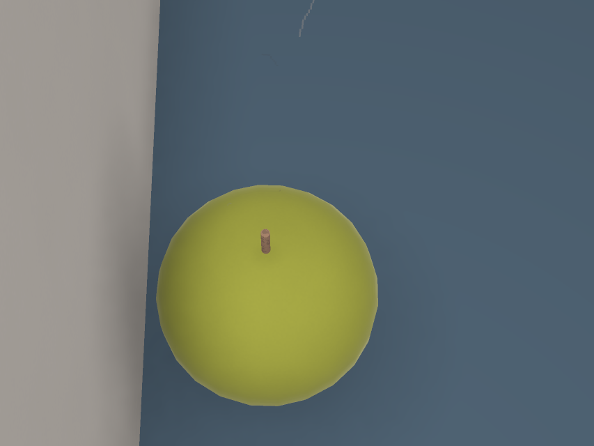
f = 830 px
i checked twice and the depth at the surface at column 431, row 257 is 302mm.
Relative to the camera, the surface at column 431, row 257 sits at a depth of 302mm.
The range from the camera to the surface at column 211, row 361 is 235mm.
